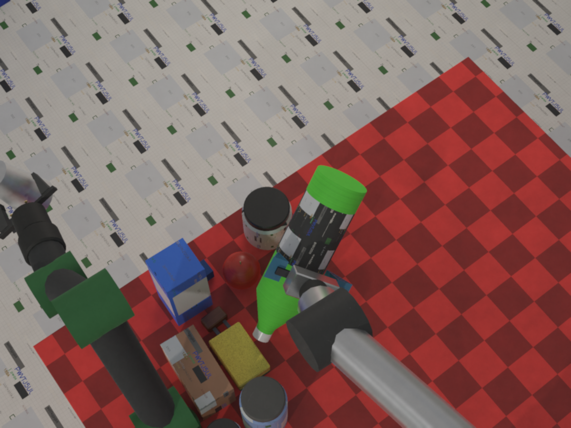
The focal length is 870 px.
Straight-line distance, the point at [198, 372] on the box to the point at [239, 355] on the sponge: 0.09 metres.
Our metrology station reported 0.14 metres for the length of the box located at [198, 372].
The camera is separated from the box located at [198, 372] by 1.37 metres.
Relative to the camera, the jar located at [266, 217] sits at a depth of 1.47 metres.
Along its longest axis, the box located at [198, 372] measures 0.14 metres.
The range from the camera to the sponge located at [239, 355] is 1.44 metres.
